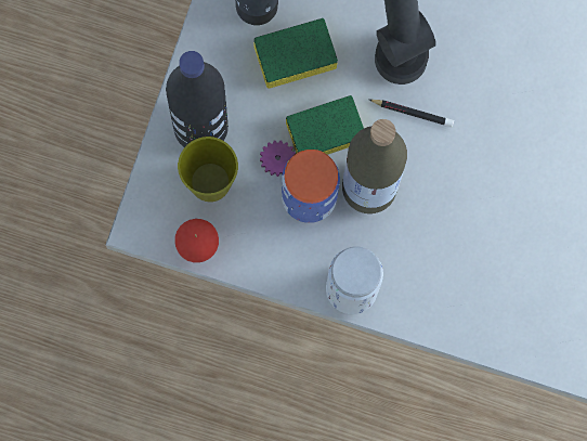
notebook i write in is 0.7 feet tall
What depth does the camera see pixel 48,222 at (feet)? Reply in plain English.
That's 11 feet.

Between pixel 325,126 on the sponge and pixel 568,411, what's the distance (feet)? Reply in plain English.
It comes to 3.7 feet.

